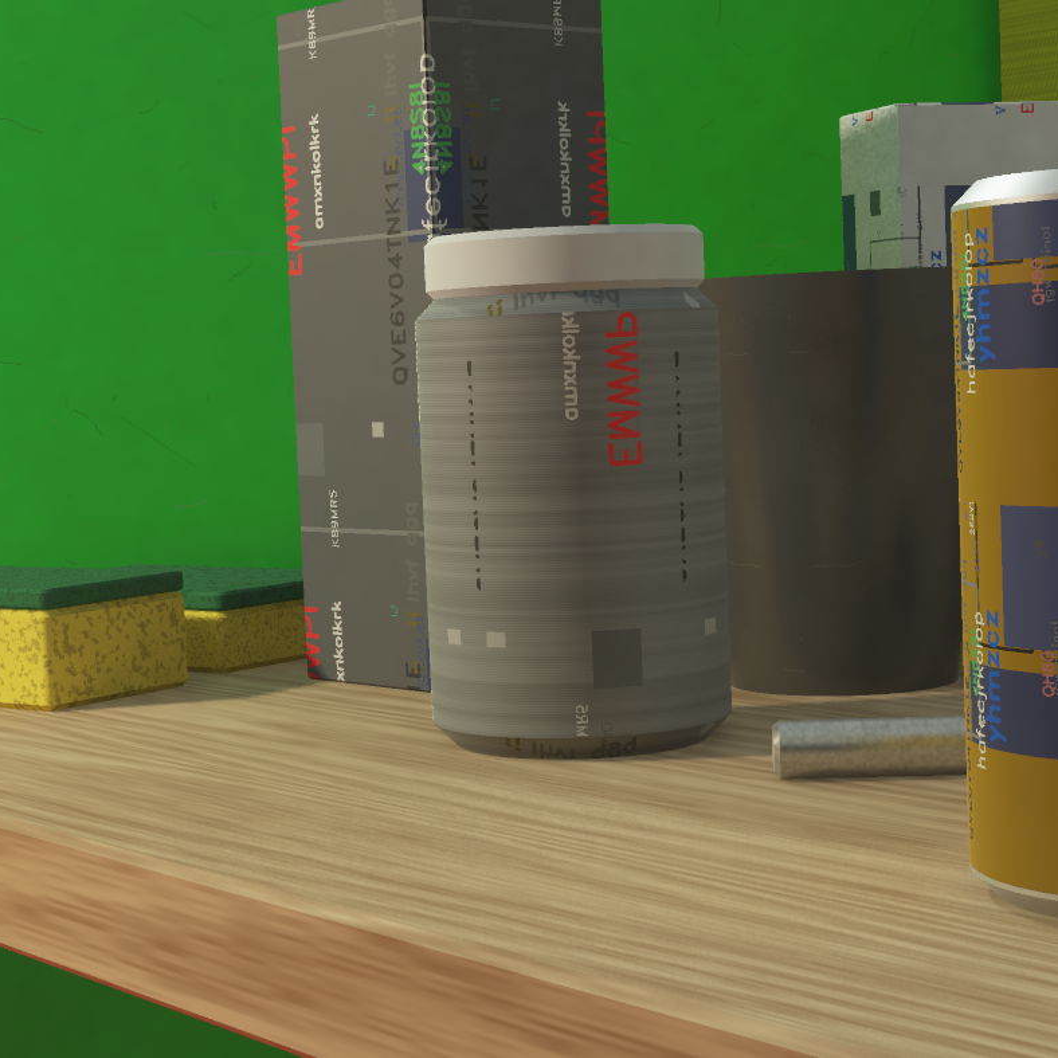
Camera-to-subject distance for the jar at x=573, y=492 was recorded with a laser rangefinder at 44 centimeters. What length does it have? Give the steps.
Distance from the camera = 44.0 cm (your figure)
Edges: (562, 227), (585, 757)
Apparent size = sqrt((585 - 562)^2 + (757 - 227)^2) = 530 px
Focal length ≈ 2460 px
Real size = distance from the camera * apparent size / focal length = 44.0 * 530 / 2460 = 9.5 cm
